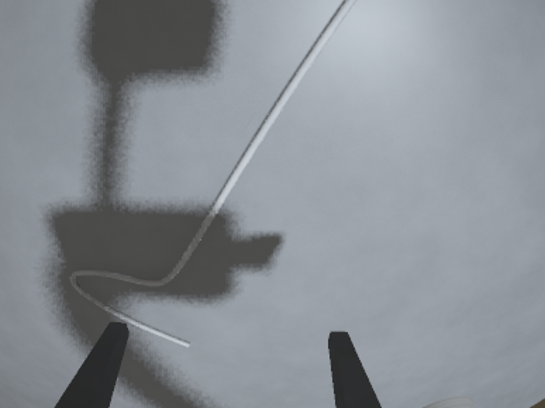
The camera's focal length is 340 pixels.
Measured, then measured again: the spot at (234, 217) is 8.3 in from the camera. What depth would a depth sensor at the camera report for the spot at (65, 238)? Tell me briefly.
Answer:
The camera is separated from the spot at (65, 238) by 8.7 in.
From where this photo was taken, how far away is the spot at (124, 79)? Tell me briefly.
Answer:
The distance from the camera to the spot at (124, 79) is 6.5 in.
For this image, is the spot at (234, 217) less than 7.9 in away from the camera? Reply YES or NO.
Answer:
NO.
